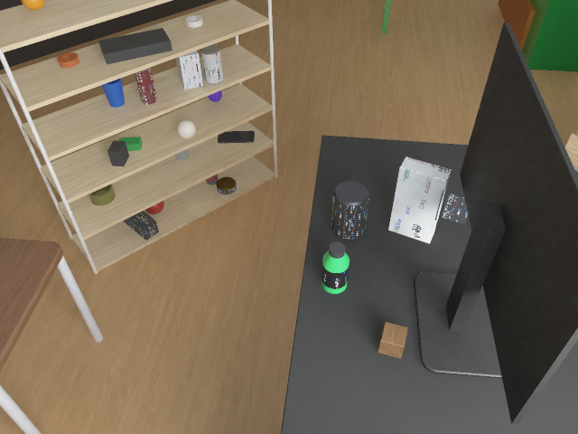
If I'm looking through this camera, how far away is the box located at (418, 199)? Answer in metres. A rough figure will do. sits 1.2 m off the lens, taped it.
1.2 m.
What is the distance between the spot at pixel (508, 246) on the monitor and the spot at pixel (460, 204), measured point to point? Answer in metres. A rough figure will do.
0.53 m.
